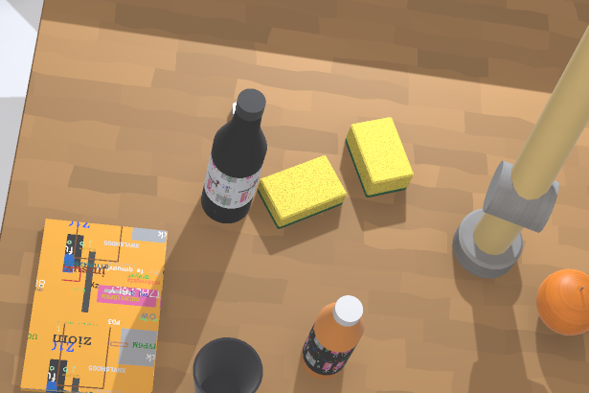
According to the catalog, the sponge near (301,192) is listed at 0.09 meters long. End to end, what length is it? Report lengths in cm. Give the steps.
Real size: about 9.0 cm, as given
There's nothing to calculate: the length is 9.0 cm.
